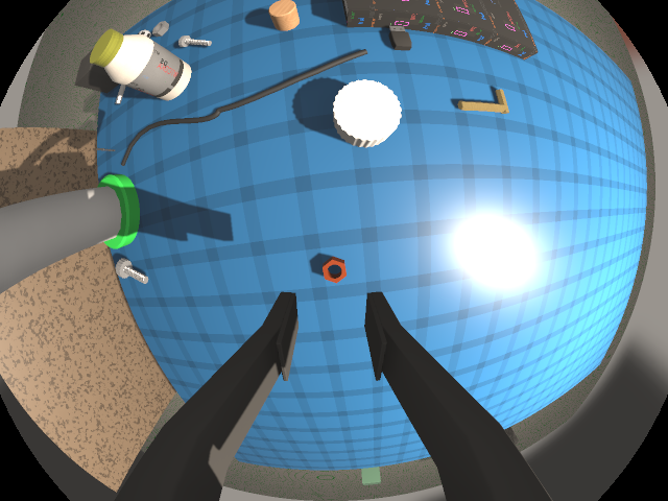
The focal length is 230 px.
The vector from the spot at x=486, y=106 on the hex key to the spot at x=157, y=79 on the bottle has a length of 30cm.
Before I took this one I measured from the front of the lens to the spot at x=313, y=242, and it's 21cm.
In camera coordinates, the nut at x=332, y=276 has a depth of 21cm.
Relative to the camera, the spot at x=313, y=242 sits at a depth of 21cm.
